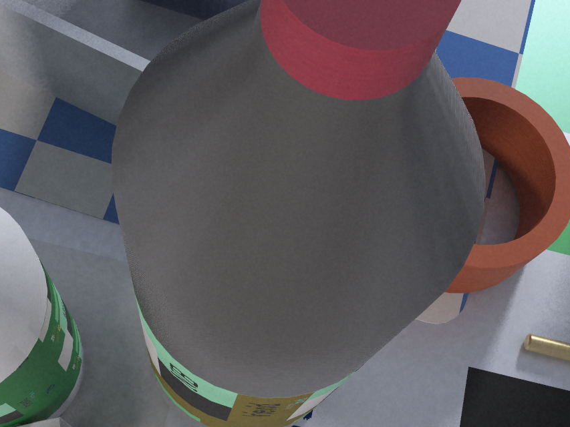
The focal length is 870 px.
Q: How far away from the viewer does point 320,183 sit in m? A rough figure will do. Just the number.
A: 0.16
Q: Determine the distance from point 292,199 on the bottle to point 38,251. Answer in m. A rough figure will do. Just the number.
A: 0.3
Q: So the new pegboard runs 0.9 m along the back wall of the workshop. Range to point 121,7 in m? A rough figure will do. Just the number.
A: 0.47
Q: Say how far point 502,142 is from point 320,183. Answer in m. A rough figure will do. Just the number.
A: 0.32
